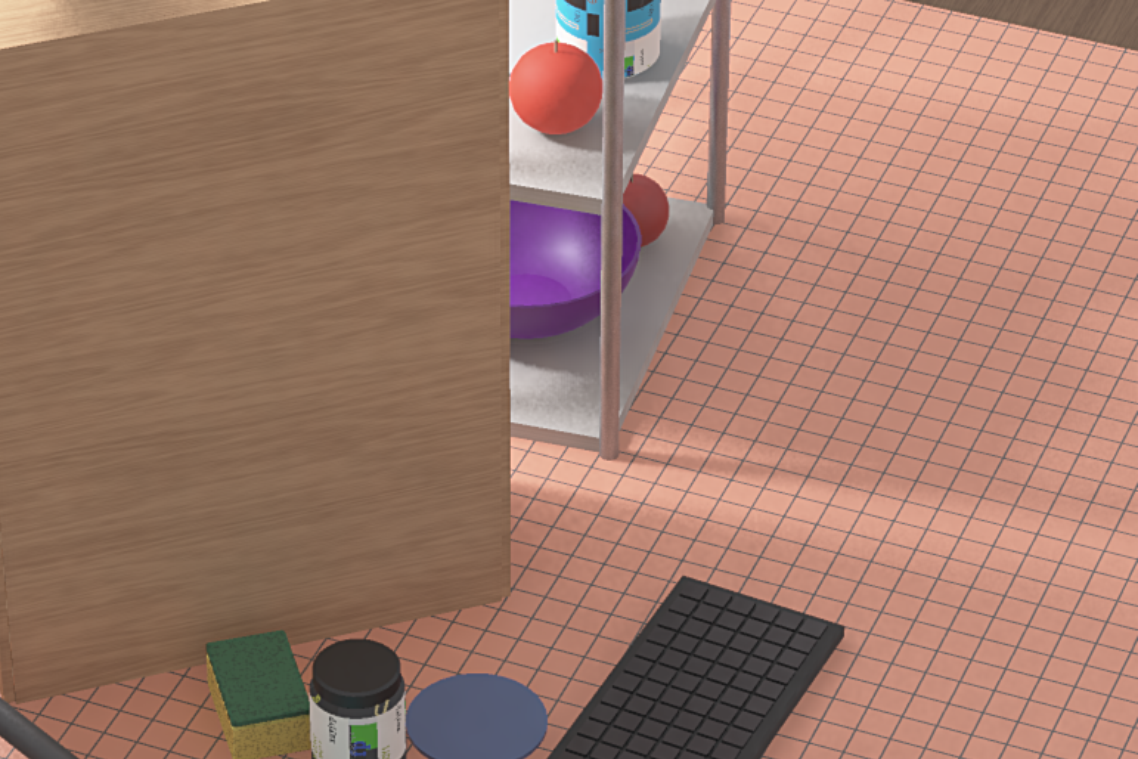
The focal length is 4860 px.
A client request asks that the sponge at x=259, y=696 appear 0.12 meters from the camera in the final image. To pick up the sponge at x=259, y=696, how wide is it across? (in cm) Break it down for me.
Depth: about 343.9 cm
Edge pixels: (214, 704), (304, 688)
Apparent size = sqrt((304 - 214)^2 + (704 - 688)^2) = 91 px
Real size = depth * apparent size / focal length = 343.9 * 91 / 4860 = 6.4 cm
